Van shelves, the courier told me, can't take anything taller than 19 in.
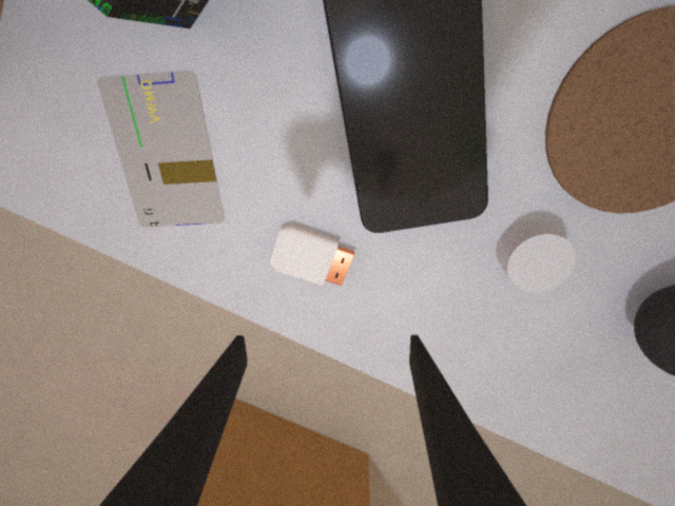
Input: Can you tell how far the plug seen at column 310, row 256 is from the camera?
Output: About 10 in from the camera.
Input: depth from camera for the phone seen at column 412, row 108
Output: That's 8.4 in.
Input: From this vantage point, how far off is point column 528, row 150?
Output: Approximately 9 in.
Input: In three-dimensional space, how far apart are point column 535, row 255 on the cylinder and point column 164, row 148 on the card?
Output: I get 8.6 in.
